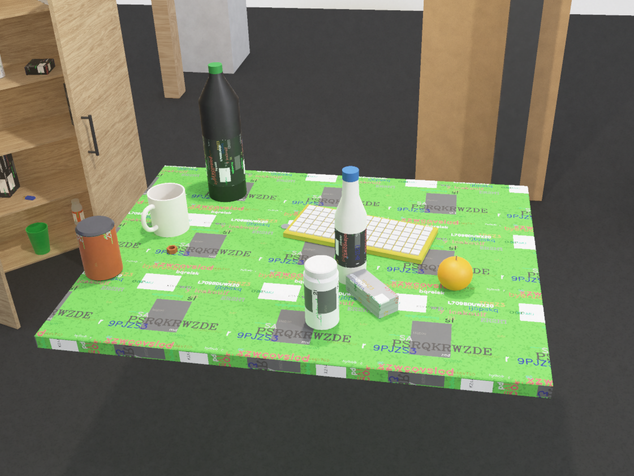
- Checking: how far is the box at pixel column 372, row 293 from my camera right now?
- About 136 centimetres.
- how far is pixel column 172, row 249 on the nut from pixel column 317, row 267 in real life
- 41 centimetres or so.
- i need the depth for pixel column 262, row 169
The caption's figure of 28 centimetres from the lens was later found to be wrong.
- The camera is 344 centimetres from pixel column 262, row 169.
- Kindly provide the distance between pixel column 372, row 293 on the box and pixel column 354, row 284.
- The distance is about 5 centimetres.
